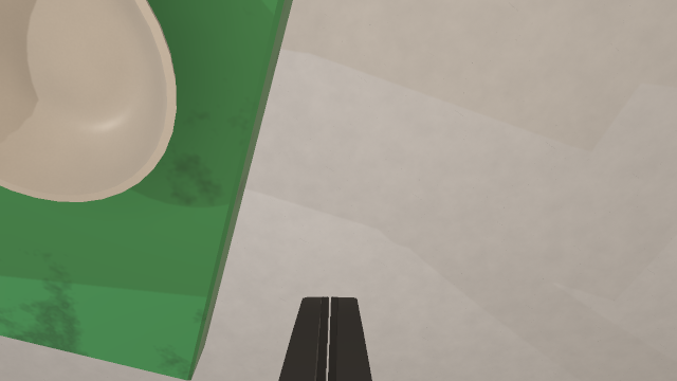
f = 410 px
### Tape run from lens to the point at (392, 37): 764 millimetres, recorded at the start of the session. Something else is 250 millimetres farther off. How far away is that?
1014 millimetres

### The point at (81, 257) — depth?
181 millimetres

